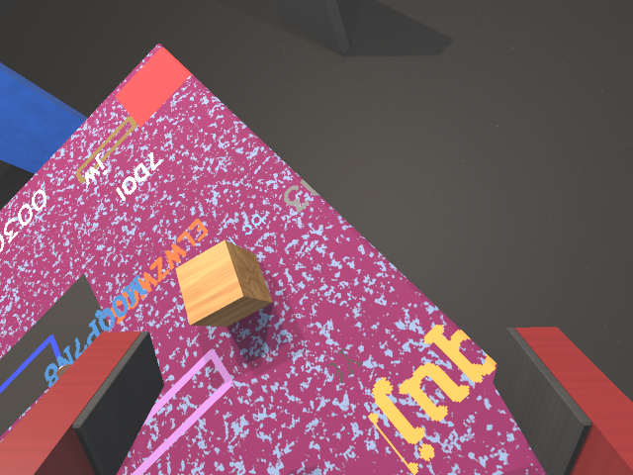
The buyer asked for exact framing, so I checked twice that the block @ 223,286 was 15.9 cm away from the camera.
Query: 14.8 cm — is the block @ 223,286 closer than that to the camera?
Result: No.
